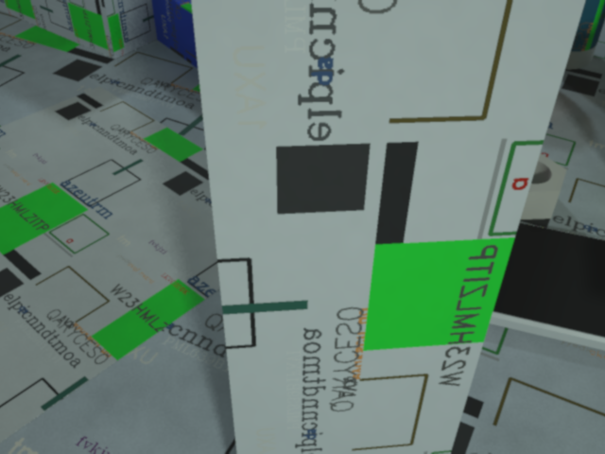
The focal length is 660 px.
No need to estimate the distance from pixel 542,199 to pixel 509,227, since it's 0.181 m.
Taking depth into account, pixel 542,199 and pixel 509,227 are 0.181 m apart.
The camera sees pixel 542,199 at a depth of 0.292 m.
